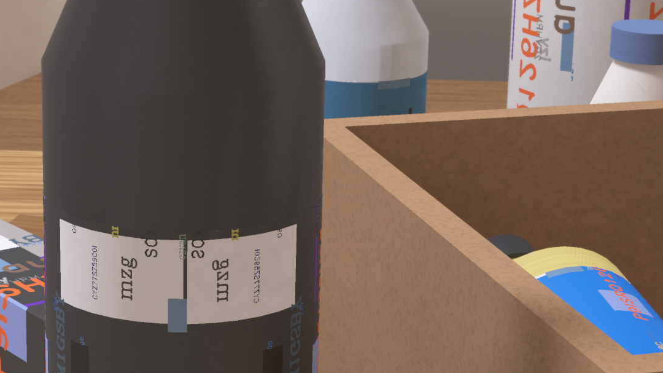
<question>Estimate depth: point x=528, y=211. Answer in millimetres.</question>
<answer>Approx. 755 mm.</answer>
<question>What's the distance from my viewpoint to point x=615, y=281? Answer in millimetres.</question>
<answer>Approx. 637 mm.</answer>
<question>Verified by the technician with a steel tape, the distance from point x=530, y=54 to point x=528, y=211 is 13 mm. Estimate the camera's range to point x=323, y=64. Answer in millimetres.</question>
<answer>Approx. 521 mm.</answer>
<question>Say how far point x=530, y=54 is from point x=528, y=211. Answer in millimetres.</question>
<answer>13 mm can't be right. It looks like about 209 mm.</answer>
